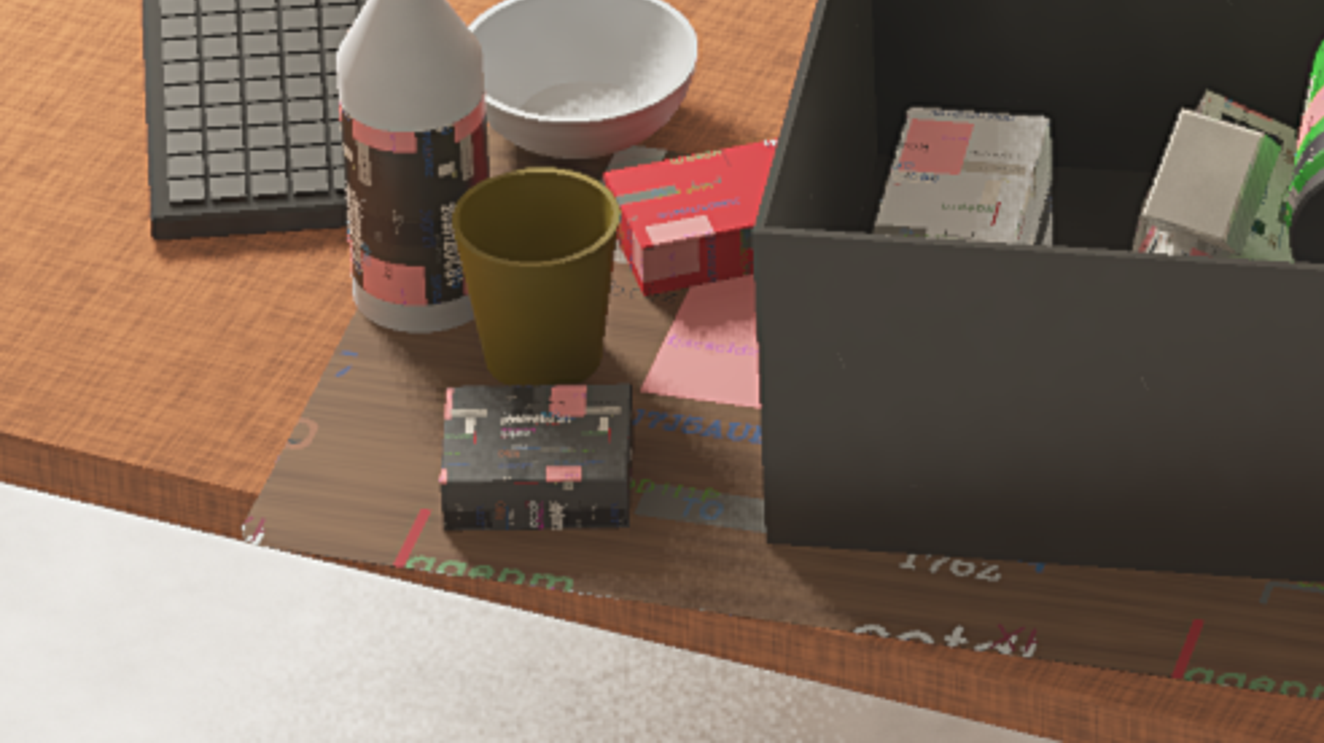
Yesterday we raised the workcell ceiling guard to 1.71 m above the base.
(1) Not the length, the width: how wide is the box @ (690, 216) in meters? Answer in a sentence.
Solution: Width-wise, the box @ (690, 216) comes in at 0.07 m.
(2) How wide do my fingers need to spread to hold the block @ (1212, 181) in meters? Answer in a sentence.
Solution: The physical width of the block @ (1212, 181) comes out to 0.05 m.
